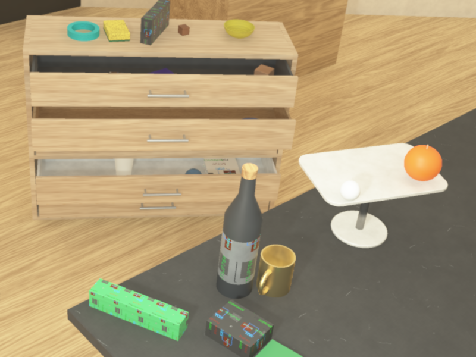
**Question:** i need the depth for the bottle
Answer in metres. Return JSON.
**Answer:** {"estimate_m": 1.55}

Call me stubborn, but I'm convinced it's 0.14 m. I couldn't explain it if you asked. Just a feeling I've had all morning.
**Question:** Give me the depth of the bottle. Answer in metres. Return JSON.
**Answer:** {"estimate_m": 1.55}

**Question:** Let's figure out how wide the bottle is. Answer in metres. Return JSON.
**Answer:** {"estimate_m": 0.07}

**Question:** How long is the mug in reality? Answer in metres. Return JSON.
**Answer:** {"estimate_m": 0.11}

